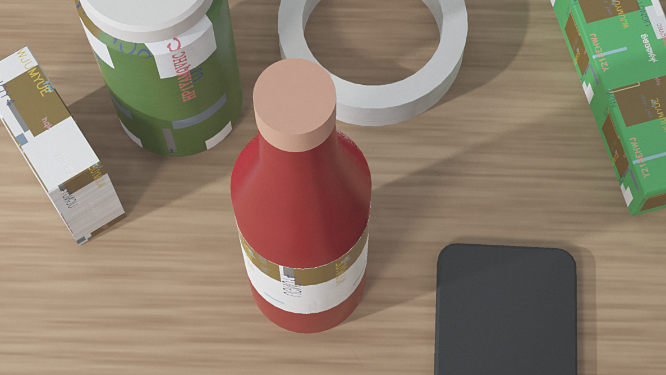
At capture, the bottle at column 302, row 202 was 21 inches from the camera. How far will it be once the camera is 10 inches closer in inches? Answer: 11 inches
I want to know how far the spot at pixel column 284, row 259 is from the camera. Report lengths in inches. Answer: 22.4 inches
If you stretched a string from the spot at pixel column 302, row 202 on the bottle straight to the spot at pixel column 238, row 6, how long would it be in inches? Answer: 9.6 inches
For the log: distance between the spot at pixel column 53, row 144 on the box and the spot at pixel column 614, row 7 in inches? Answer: 11.7 inches
